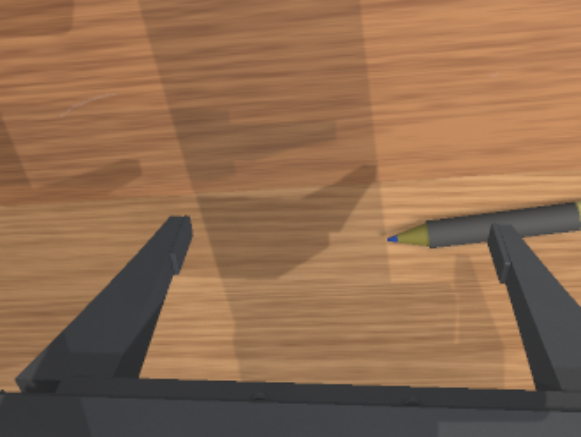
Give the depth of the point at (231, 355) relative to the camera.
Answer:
Along the camera's viewing axis, the point at (231, 355) is 372 mm out.
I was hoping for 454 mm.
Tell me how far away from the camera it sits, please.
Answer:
Measured from the camera, the point at (231, 355) is 372 mm away.
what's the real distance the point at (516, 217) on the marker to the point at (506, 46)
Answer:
The 3D distance between the point at (516, 217) on the marker and the point at (506, 46) comes to 89 mm.
